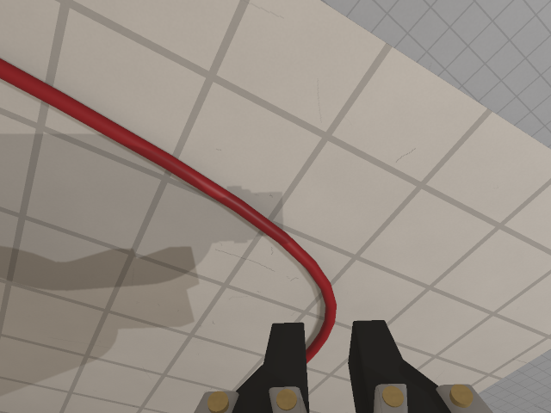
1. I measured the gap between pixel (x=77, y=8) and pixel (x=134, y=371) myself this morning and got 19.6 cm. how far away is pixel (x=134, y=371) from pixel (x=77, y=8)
19.6 cm
